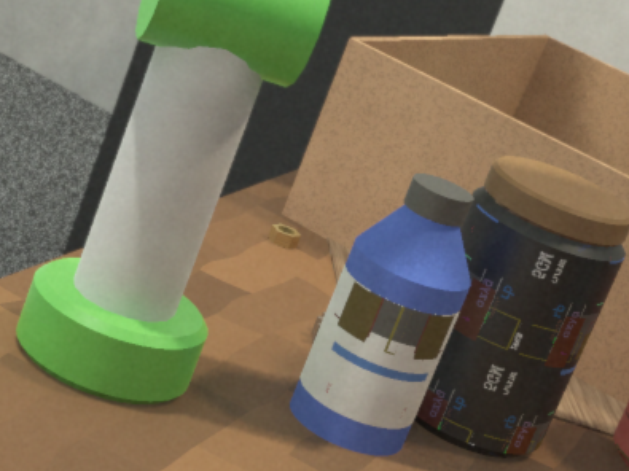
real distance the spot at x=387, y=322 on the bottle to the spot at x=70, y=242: 214.3 cm
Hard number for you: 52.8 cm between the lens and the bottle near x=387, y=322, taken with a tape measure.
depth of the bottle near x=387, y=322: 52.8 cm
